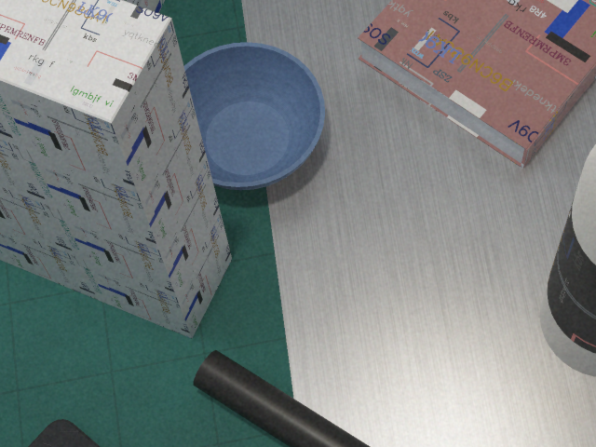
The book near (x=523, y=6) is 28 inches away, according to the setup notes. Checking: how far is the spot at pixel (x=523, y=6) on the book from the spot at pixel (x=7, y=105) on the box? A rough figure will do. I get 13 inches.
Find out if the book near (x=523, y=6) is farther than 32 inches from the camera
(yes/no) no
